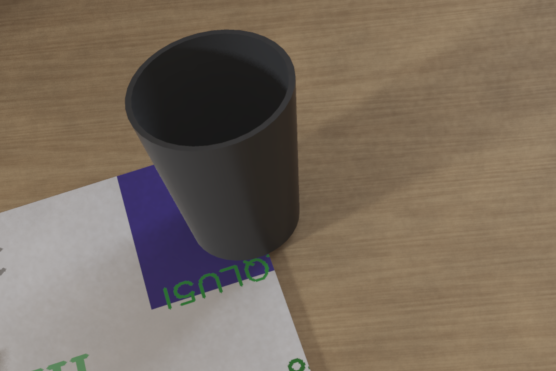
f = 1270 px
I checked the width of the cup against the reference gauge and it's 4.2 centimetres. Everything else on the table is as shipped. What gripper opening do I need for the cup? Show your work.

True size ≈ 4.2 cm (given)
So the width is 4.2 cm.
